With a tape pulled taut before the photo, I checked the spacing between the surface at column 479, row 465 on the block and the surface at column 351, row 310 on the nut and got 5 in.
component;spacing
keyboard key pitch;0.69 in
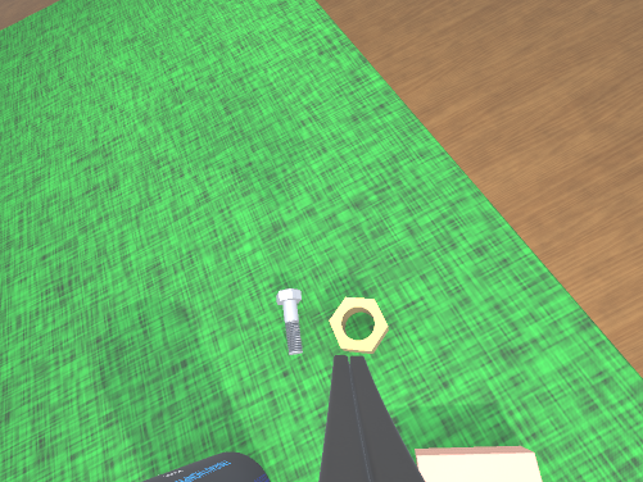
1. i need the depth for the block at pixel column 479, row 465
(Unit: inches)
Depth: 8 in.
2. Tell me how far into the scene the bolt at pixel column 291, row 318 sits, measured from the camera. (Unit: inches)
It's 11 in away.
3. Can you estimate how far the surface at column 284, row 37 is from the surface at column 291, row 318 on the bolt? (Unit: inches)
Straight line: 15 in.
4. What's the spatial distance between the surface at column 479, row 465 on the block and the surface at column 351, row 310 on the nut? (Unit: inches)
I get 5 in.
